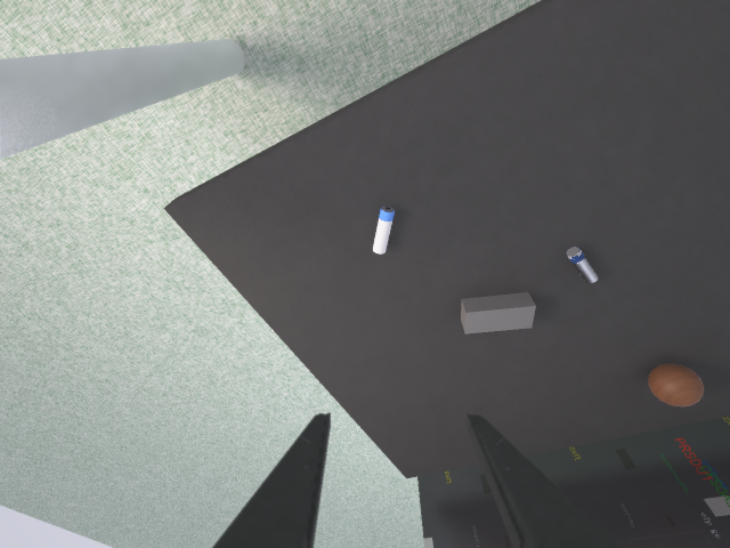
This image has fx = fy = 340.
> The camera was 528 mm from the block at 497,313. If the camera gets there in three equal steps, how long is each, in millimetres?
176 mm.
